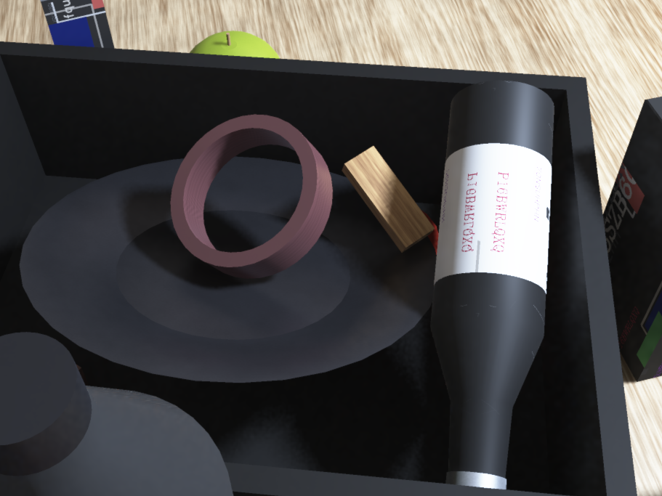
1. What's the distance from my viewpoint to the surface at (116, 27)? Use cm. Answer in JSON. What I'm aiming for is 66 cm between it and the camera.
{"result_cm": 79.1}
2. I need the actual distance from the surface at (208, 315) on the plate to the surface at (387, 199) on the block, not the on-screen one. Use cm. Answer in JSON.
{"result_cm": 13.1}
